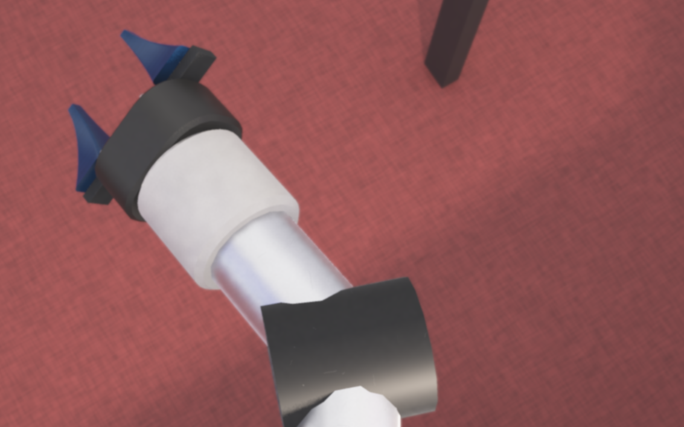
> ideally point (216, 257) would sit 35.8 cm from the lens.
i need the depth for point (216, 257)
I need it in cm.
~45.8 cm
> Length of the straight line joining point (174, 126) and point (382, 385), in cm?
~15.3 cm
